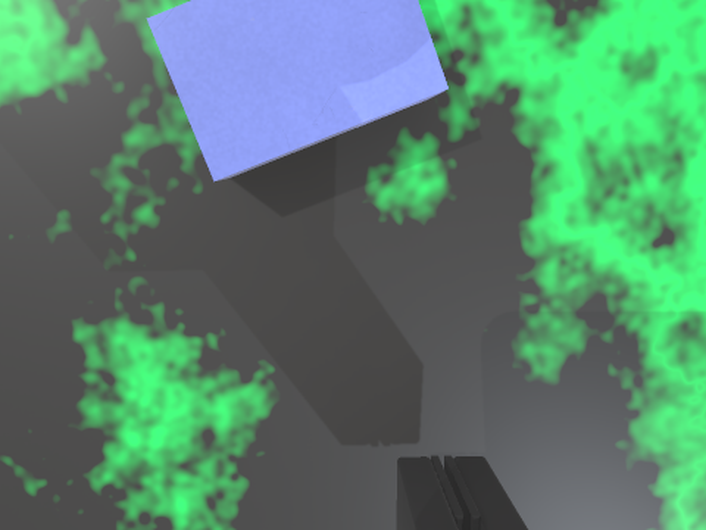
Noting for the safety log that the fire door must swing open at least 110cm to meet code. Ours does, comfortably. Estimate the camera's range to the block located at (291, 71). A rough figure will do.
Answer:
The block located at (291, 71) sits about 10cm away.
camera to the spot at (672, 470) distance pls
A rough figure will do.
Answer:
Close to 13cm.
